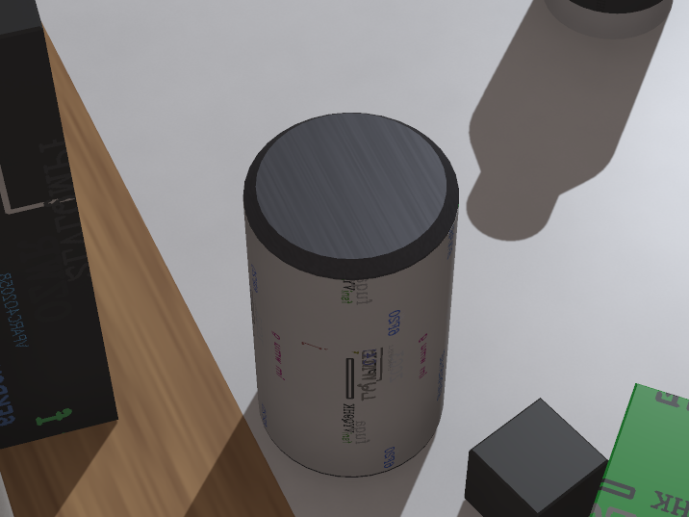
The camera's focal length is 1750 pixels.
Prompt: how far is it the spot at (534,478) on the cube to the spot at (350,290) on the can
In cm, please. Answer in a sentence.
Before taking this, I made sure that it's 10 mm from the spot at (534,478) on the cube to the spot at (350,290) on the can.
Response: That 10 mm doesn't fit this picture. I'd estimate 10.1 cm.

